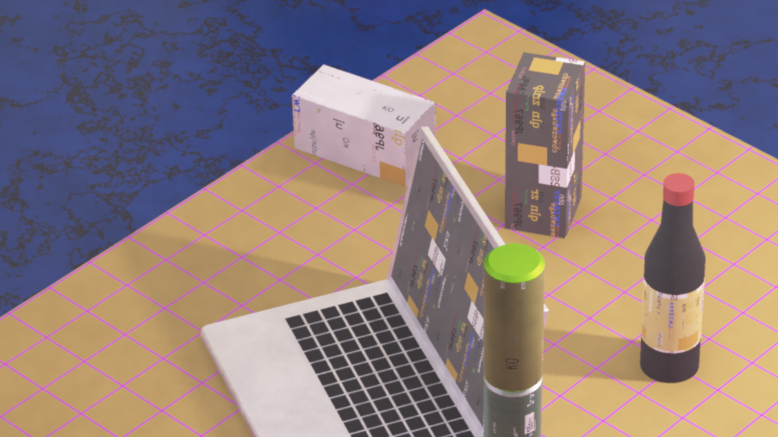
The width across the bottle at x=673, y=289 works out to 0.06 m.
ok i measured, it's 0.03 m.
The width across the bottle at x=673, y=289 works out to 0.03 m.
